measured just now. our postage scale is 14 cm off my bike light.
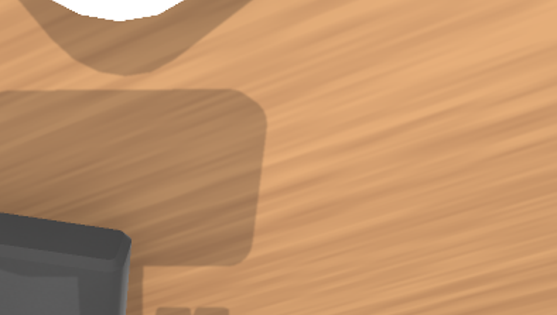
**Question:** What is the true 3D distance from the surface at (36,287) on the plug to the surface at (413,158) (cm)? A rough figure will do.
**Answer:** 10

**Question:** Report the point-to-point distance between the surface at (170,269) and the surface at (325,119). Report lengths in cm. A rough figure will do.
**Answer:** 6

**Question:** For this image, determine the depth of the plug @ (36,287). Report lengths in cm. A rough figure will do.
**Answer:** 11

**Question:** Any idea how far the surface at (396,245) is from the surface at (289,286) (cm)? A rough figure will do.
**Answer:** 3

